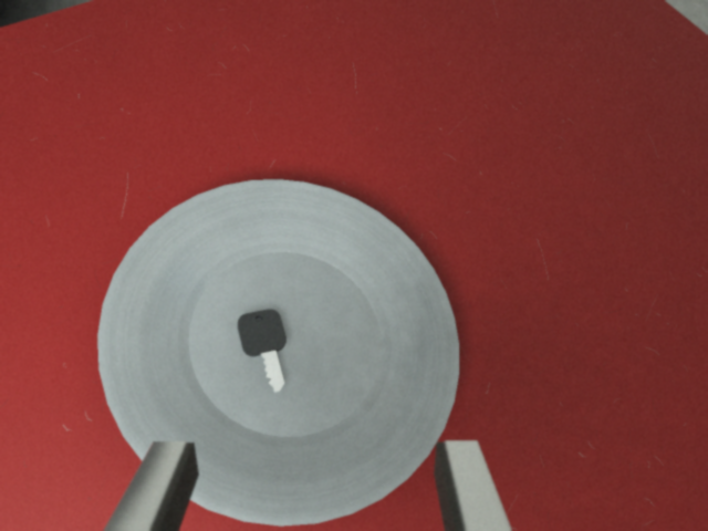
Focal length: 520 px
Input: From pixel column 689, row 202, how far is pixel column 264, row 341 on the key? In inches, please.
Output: 14.8
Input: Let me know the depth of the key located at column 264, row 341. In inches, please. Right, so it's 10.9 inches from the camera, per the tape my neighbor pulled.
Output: 10.9
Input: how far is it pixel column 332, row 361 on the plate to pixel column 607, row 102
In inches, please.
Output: 14.5
